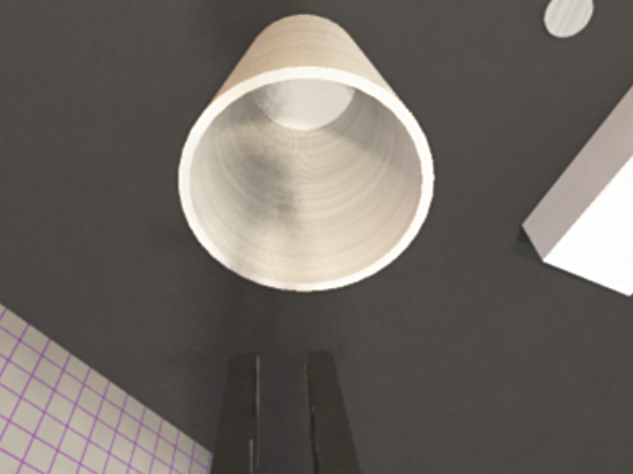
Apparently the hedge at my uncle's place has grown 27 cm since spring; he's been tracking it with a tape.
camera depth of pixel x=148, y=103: 27 cm
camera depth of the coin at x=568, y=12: 25 cm
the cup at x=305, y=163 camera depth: 25 cm
